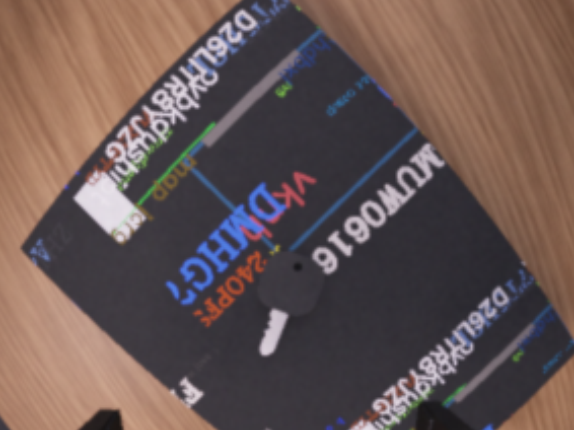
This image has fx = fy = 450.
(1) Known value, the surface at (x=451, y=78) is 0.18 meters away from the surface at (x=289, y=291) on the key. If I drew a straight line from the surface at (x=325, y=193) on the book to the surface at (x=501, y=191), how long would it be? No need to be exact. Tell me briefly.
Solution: 0.14 meters
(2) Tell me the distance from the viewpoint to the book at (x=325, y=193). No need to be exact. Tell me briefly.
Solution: Depth: 0.25 meters.
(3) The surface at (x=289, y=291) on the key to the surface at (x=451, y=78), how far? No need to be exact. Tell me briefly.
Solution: 0.18 meters, as you mentioned.
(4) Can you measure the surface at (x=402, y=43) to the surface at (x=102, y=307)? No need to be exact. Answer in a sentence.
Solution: It comes to 0.25 meters.
